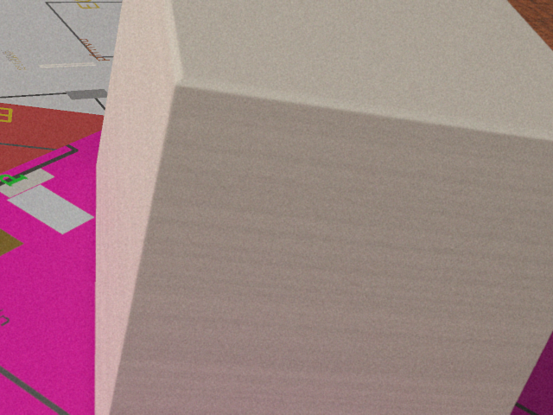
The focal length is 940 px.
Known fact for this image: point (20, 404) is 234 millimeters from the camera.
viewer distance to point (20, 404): 234 millimeters
